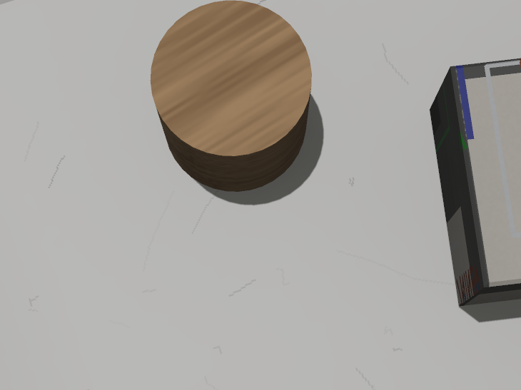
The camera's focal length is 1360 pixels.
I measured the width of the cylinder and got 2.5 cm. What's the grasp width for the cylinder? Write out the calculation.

Physical span ≈ 2.5 cm (as stated)
So the width is 2.5 cm.
